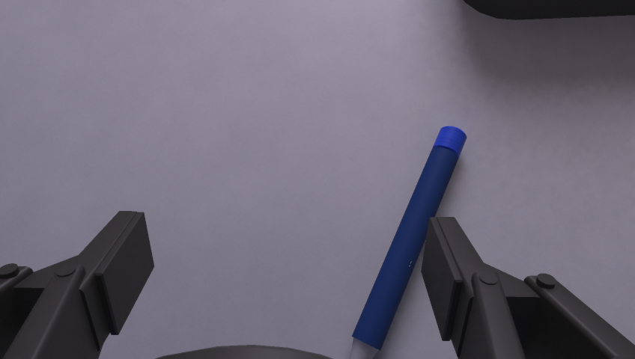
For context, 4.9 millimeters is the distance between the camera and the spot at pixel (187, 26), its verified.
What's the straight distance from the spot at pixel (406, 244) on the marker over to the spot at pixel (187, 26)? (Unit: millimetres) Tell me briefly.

157 millimeters or so.

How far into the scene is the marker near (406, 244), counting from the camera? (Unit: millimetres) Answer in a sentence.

I'd estimate 175 millimeters.

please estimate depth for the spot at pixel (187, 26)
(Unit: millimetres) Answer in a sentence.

That 4.9 millimeters doesn't fit this picture. I'd estimate 230 millimeters.

